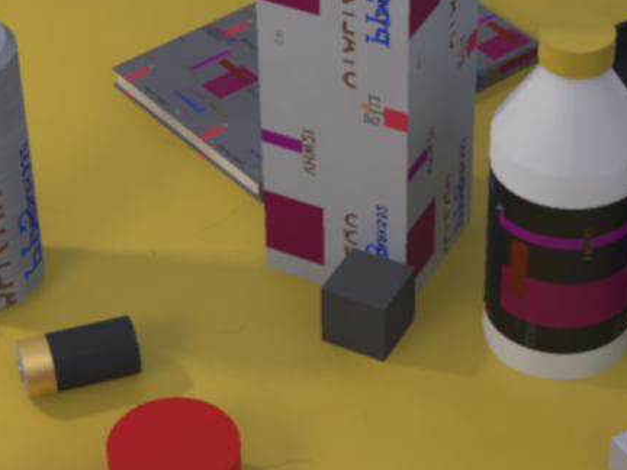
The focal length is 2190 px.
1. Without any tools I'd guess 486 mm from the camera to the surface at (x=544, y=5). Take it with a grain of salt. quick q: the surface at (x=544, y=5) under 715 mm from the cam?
no
